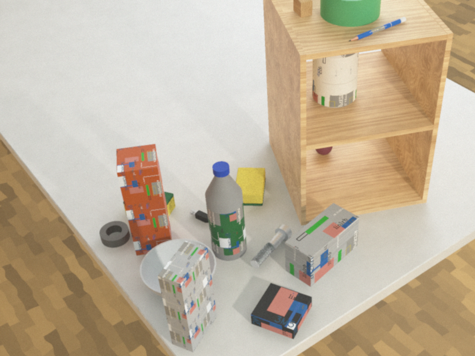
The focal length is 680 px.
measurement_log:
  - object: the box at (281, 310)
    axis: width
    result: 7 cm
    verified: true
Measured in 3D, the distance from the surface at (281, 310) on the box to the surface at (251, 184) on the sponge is 27 cm.
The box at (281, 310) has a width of 7 cm.
